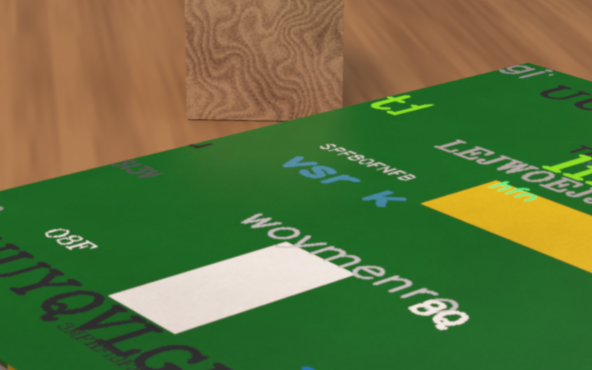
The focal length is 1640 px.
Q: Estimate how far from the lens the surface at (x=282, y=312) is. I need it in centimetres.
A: 28.9
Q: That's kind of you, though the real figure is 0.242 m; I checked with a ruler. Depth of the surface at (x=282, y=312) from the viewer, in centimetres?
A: 24.2
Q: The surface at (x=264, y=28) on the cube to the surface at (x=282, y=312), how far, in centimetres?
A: 12.2
